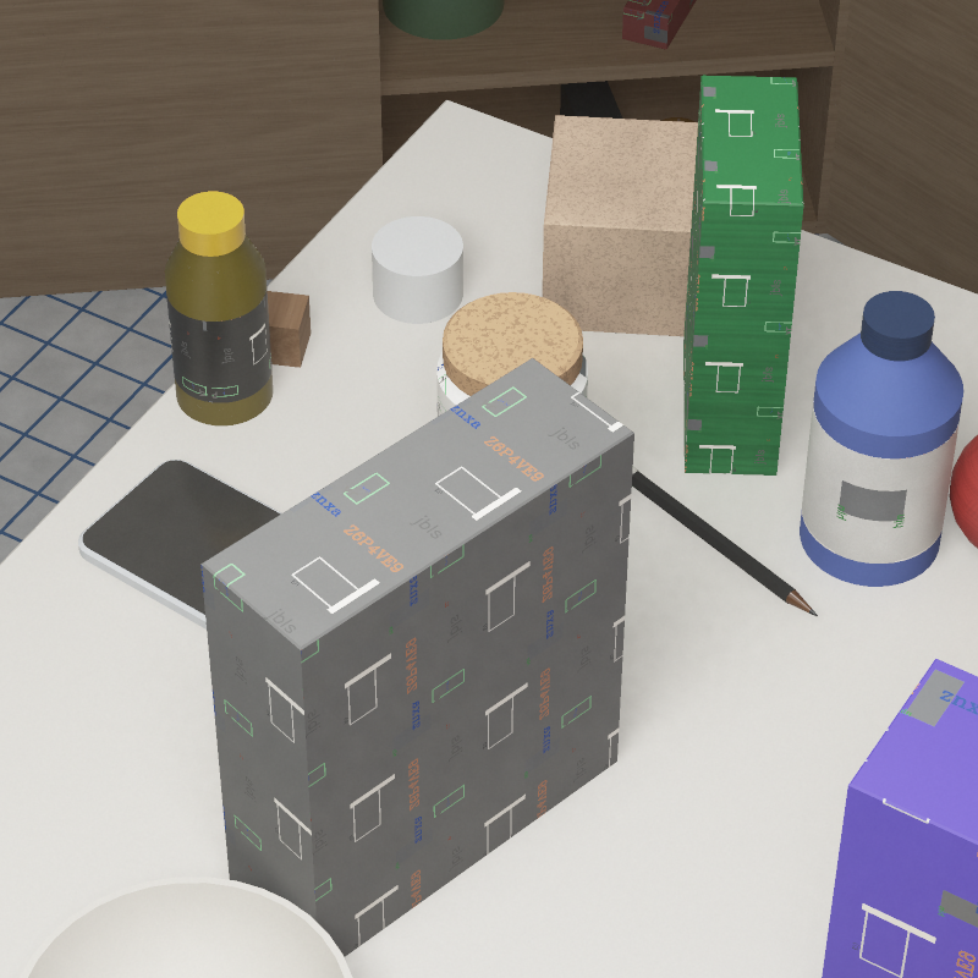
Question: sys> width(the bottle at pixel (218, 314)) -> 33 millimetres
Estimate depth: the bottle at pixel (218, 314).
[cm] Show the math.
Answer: Real span = 3.3 cm (your figure)
Edges: (169, 312), (266, 305)
Span in the image = sqrt((266 - 169)^2 + (312 - 305)^2) = 97 px
Focal length ≈ 3070 px
Depth = focal length * real span / span in the image = 3070 * 3.3 / 97 = 104.4 cm
